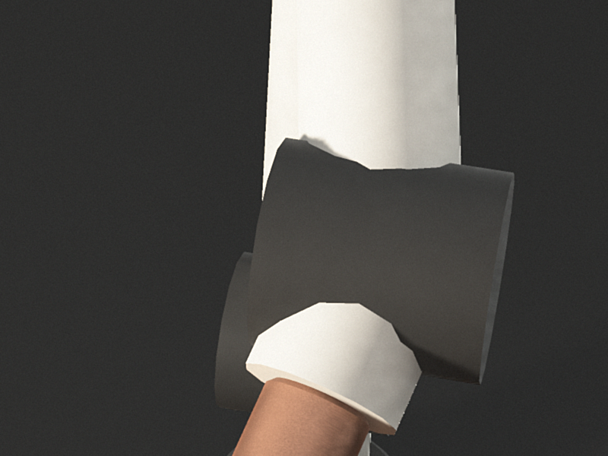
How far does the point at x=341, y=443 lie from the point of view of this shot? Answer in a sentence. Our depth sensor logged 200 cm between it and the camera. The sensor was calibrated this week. The camera is 200 cm from the point at x=341, y=443.
